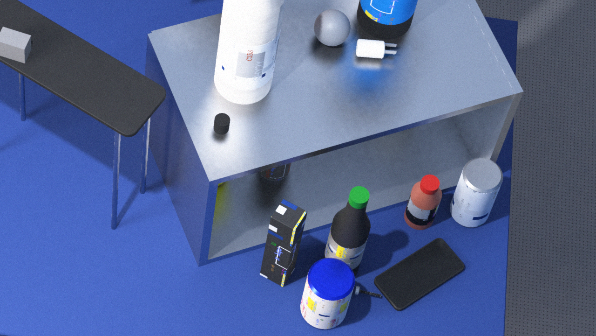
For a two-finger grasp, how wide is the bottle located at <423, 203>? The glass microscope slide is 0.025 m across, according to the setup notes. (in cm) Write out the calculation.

Distance from the camera ≈ 290.2 cm
Endpoints: (409, 197), (438, 206)
Apparent span = √((438 - 409)² + (206 - 197)²) = 30 px
Focal length ≈ 1800 px
Real span = distance from the camera × apparent span / focal length = 290.2 × 30 / 1800 = 4.8 cm
